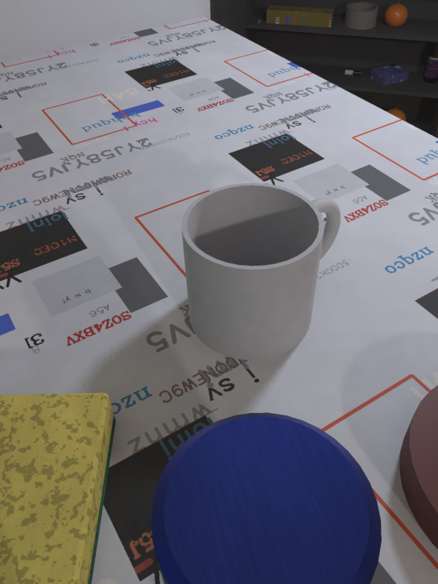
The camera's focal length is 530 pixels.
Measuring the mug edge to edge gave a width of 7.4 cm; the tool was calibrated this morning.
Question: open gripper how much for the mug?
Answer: 7.4 cm

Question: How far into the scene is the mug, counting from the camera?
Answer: 27 cm

